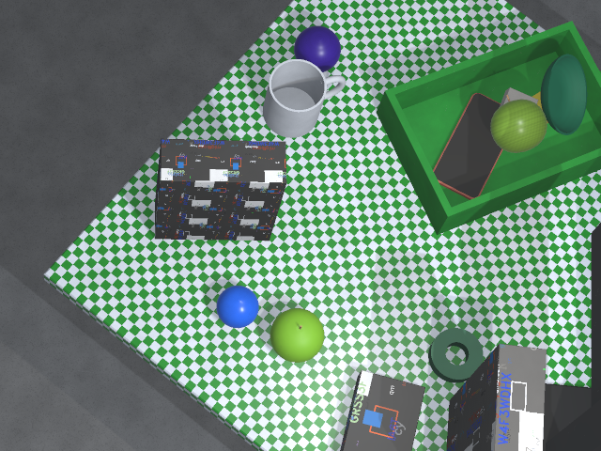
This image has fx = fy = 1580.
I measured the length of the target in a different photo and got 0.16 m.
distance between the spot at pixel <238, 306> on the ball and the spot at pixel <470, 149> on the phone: 0.42 m
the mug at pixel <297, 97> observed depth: 2.25 m
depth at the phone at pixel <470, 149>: 2.24 m
